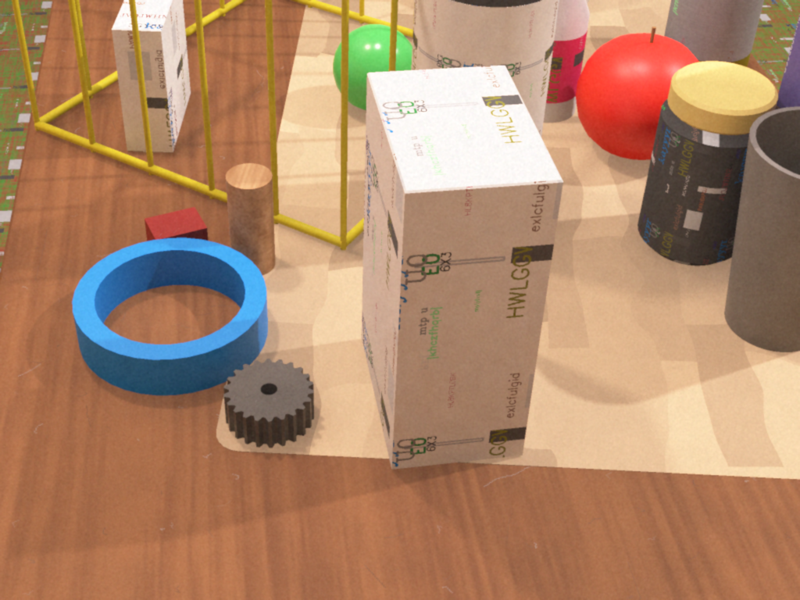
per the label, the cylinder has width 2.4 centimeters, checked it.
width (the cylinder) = 2.4 centimeters
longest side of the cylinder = 5.3 centimeters
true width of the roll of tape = 9.5 centimeters
